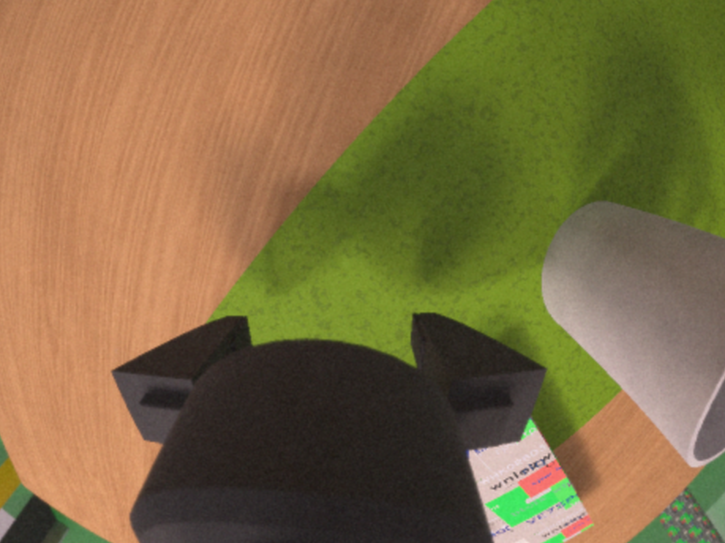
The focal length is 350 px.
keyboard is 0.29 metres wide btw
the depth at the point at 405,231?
0.156 metres.

